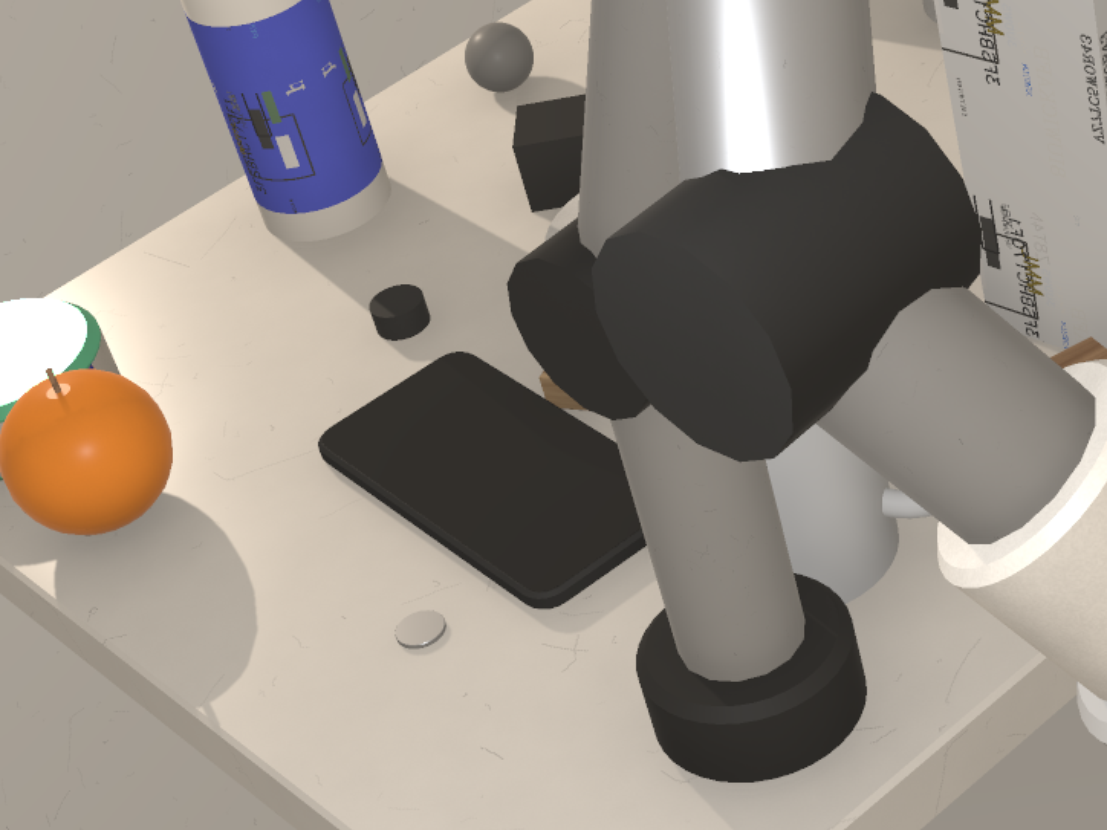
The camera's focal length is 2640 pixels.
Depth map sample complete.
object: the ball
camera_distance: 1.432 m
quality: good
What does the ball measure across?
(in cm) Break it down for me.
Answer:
Depth = 143.2 cm (from the question)
Endpoints: (465, 56), (532, 56)
Apparent size = 532 − 465 = 67 px
True size = depth × apparent size / focal length = 143.2 × 67 / 2640 = 3.6 cm
